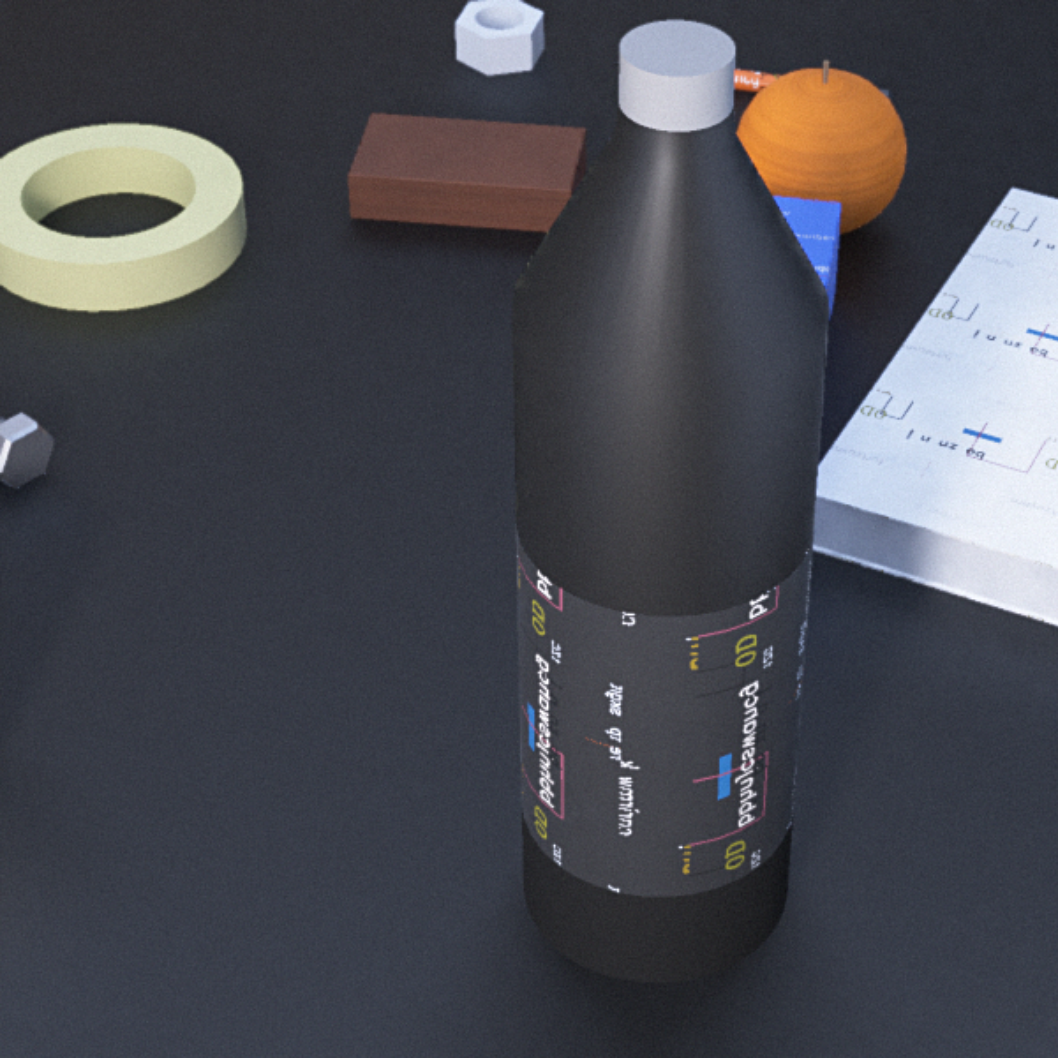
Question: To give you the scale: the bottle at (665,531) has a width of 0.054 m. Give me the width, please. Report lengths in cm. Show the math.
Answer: Real size ≈ 5.4 cm (from the question)
So the width is 5.4 cm.
